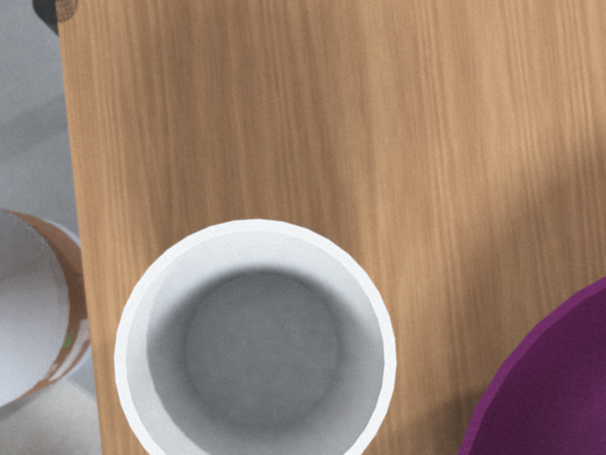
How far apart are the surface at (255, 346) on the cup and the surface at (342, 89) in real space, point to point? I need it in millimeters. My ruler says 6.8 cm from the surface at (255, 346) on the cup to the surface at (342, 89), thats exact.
68 mm

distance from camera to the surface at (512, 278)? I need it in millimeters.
525 mm

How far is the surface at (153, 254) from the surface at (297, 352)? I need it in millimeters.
44 mm

